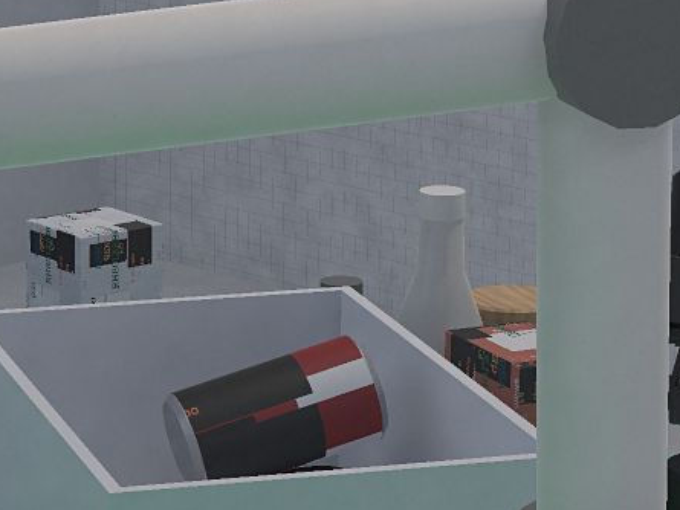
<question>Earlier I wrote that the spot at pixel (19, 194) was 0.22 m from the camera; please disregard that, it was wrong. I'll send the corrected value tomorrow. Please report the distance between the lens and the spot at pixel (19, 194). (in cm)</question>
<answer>554 cm.</answer>
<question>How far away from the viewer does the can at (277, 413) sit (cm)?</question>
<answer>195 cm.</answer>
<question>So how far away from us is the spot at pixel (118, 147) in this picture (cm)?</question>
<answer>148 cm.</answer>
